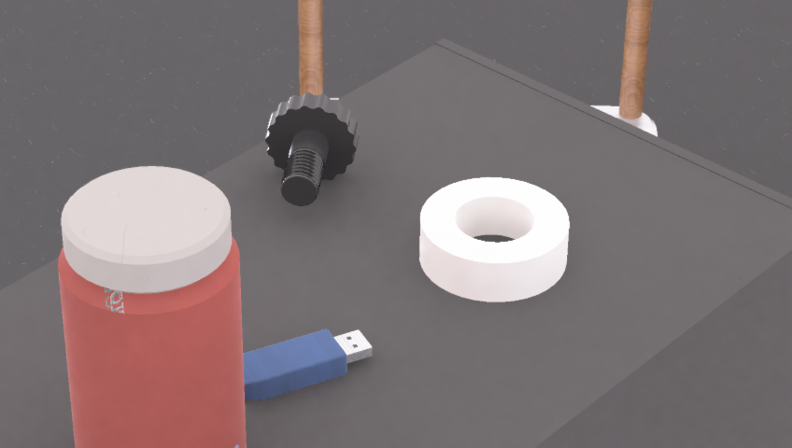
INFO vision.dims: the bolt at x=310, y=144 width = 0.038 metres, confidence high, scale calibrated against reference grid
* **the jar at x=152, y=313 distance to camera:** 0.701 metres
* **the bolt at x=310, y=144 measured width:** 0.038 metres
